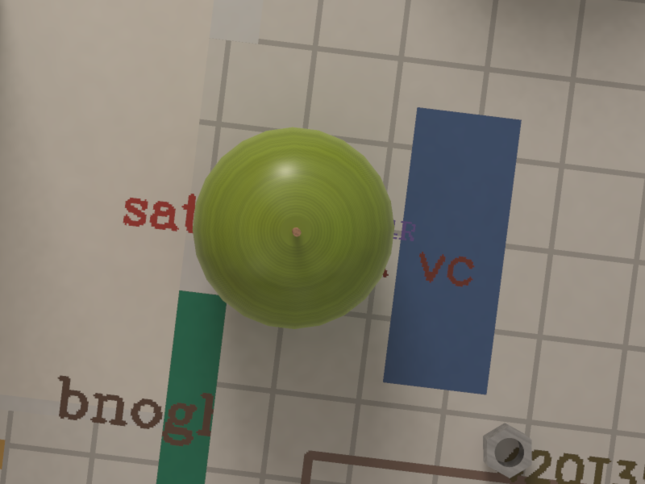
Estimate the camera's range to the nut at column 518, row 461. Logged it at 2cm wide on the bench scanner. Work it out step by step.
Physical span = 2.0 cm (as stated)
Edges: (483, 437), (531, 463)
Apparent span = √((531 - 483)² + (463 - 437)²) = 55 px
Focal length ≈ 1300 px
Depth = focal length × physical span / apparent span = 1300 × 2.0 / 55 = 47.3 cm
